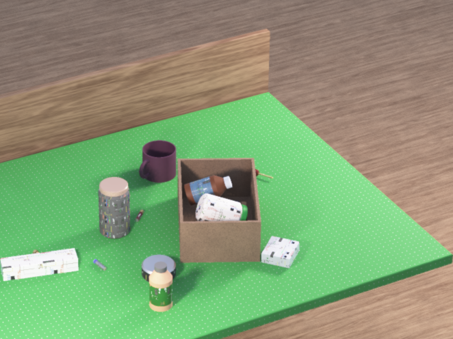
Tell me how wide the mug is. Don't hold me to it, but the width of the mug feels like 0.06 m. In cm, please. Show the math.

Depth ≈ 452.4 cm
Endpoints: (142, 161), (176, 161)
Size in pixels = 176 - 142 = 34 px
Focal length ≈ 1690 px
True size = depth × size in pixels / focal length = 452.4 × 34 / 1690 = 9.1 cm
